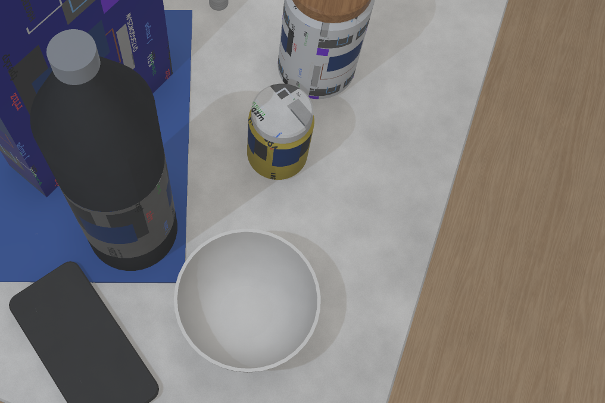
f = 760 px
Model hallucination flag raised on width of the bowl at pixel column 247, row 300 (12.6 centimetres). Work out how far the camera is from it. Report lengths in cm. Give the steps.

Real size ≈ 12.8 cm
Edges: (187, 258), (306, 342)
Size in the image = √((306 - 187)² + (342 - 258)²) = 146 px
Distance from the camera = focal length × real size / size in the image = 760 × 12.8 / 146 = 66.6 cm
